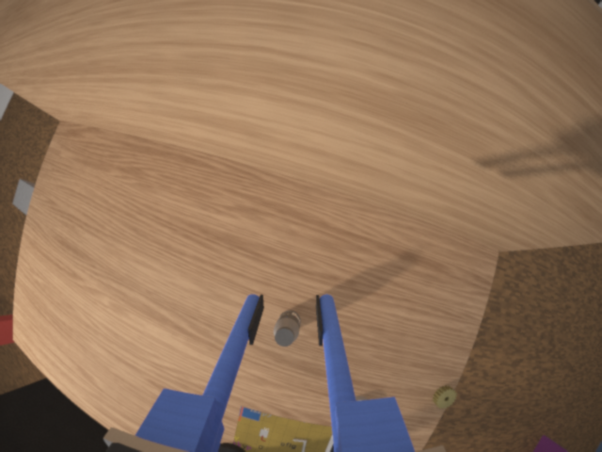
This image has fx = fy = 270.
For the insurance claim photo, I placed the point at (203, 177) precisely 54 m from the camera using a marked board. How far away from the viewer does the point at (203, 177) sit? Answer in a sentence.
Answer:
54 m can't be right. It looks like about 54.4 cm.
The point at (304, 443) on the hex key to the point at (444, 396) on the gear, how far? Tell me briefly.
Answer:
About 33 cm.
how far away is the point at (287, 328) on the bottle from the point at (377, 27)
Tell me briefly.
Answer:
39.2 cm
